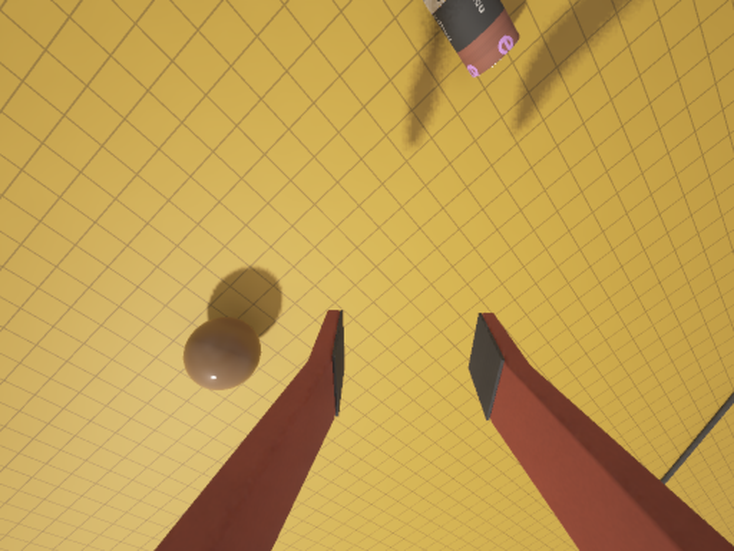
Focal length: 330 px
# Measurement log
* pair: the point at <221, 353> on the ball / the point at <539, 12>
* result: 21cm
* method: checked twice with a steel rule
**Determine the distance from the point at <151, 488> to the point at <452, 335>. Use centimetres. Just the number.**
23.5

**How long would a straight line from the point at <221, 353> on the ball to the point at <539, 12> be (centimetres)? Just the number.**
21

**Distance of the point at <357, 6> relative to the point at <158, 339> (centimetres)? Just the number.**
19.1

